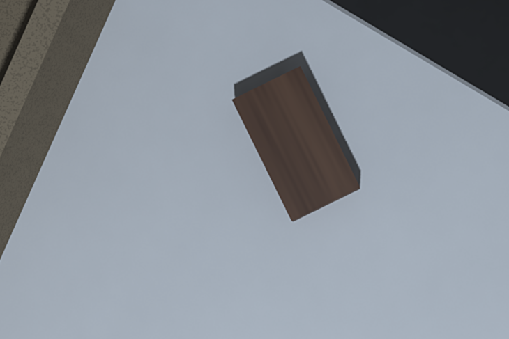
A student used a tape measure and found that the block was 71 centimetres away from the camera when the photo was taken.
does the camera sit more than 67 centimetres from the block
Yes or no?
yes
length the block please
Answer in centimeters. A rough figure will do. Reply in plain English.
7 centimetres.
